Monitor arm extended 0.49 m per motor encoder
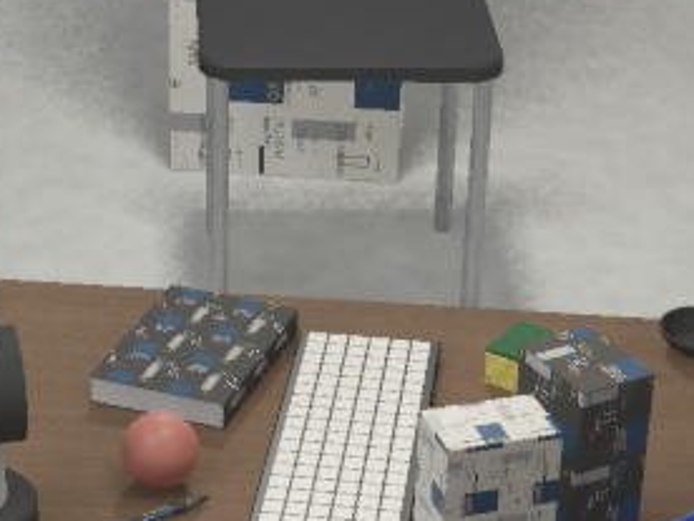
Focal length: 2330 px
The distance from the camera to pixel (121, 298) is 2.2 m.
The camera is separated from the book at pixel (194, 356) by 2.1 m.
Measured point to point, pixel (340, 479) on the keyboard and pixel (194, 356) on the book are 0.2 m apart.
